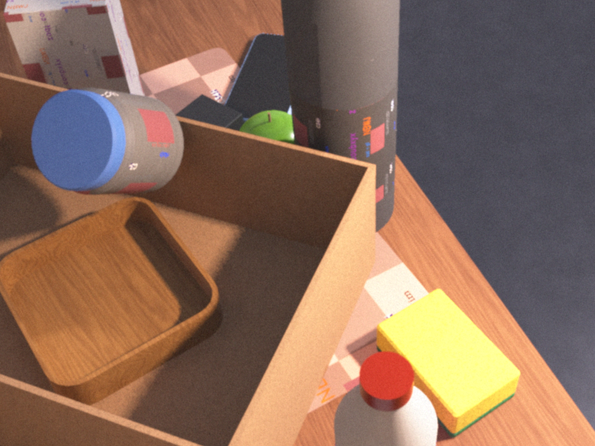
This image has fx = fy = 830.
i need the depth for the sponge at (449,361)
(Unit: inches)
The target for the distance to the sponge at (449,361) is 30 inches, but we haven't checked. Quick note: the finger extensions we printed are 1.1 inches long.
24 inches.

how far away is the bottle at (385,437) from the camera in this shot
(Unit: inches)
18 inches.

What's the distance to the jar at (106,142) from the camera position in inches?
24 inches.

